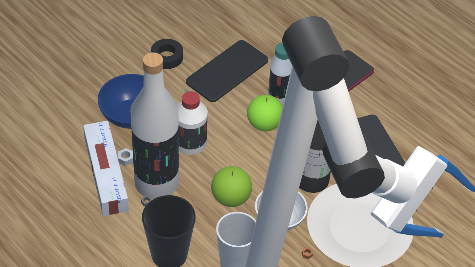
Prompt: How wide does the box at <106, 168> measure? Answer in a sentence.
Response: It measures about 0.05 metres.

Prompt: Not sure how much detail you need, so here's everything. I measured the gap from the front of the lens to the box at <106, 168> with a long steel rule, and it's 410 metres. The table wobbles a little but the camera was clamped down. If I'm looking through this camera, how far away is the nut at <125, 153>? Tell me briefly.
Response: 1.89 metres from the camera.

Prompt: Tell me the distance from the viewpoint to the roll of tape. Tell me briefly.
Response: Depth: 2.05 metres.

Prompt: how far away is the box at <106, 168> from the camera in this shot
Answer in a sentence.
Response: 410 metres can't be right. It looks like about 1.83 metres.

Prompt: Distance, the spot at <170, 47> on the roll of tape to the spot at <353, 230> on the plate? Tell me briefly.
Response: About 0.52 metres.

